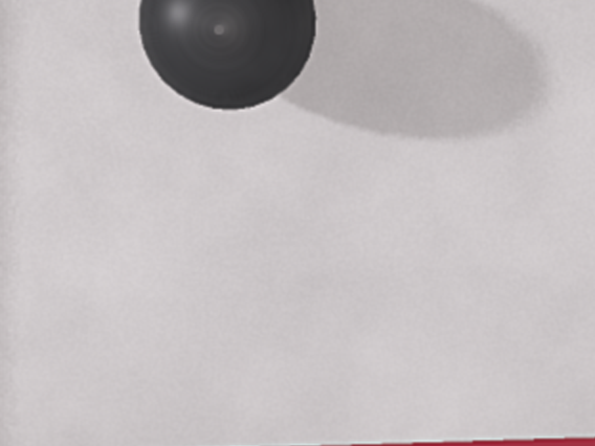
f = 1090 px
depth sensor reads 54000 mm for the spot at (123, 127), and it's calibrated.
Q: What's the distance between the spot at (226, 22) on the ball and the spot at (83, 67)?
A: 54 mm
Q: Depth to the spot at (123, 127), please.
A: I think there's been a mix-up: it looks like 257 mm, not 54000 mm.
